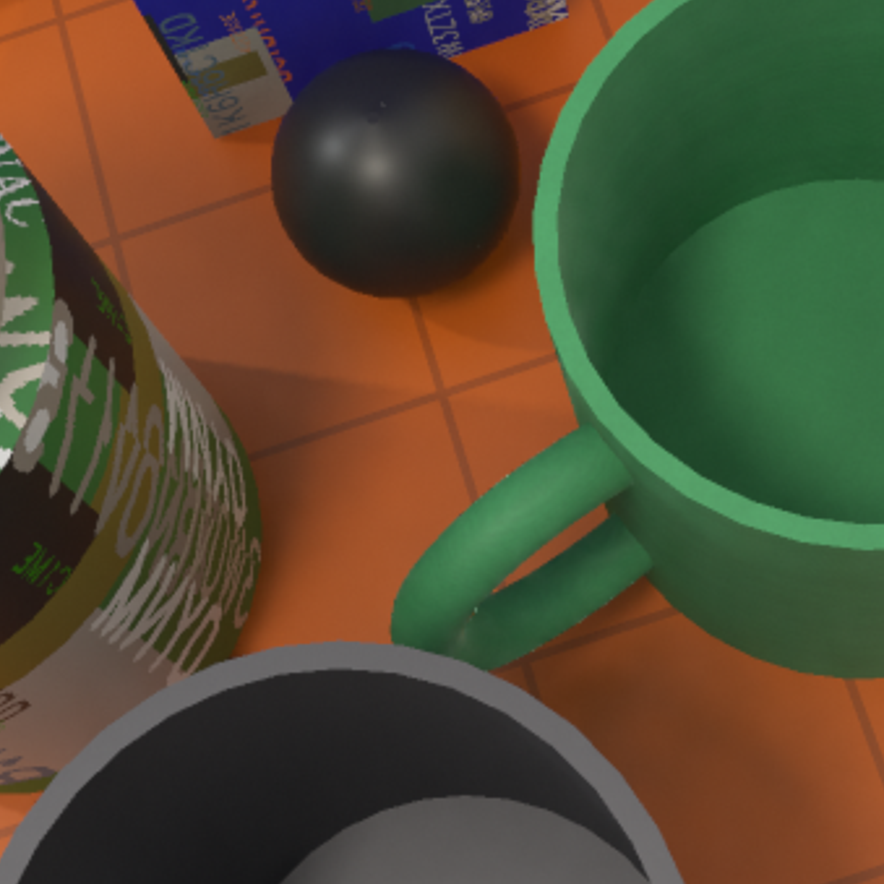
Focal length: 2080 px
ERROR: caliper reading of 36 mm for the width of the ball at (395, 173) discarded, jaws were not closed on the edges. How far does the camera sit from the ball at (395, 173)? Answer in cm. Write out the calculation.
Actual size ≈ 3.8 cm
Opposite edges: (308, 85), (483, 260)
Size in pixels = √((483 - 308)² + (260 - 85)²) = 247 px
Distance from the camera = focal length · actual size / size in pixels = 2080 · 3.8 / 247 = 32.0 cm
